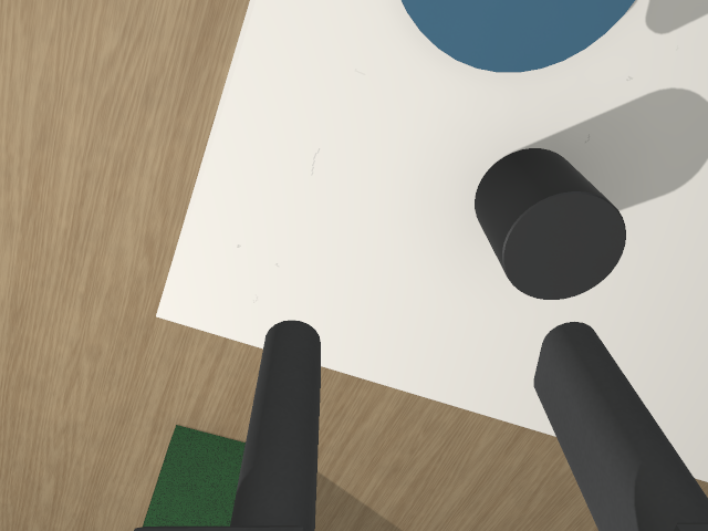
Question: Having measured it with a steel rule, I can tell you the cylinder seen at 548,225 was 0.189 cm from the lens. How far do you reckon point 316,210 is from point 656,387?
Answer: 0.199 metres

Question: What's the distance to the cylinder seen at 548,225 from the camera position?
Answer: I think there's been a mix-up: it looks like 0.189 metres, not 0.189 cm.

